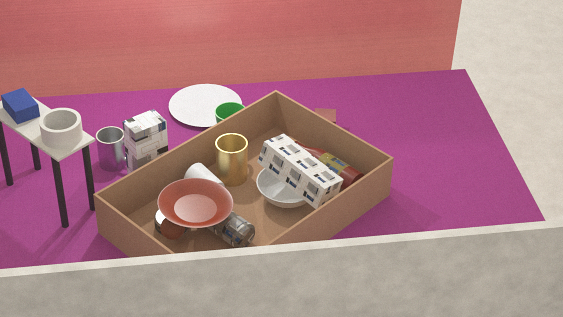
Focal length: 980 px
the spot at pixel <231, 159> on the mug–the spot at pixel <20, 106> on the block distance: 52 centimeters
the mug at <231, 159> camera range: 240 centimeters
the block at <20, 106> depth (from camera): 227 centimeters
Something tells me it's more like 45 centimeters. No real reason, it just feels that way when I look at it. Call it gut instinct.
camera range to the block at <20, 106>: 227 centimeters
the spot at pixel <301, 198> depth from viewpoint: 242 centimeters
